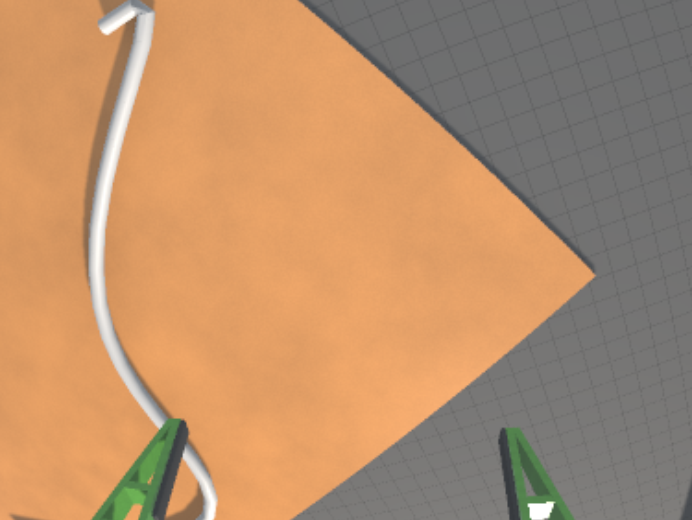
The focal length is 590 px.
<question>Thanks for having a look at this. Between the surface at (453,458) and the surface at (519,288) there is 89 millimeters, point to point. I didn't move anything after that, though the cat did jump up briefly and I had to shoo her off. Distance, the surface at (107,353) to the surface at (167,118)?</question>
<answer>Approx. 113 millimeters</answer>
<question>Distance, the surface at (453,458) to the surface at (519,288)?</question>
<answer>89 millimeters</answer>
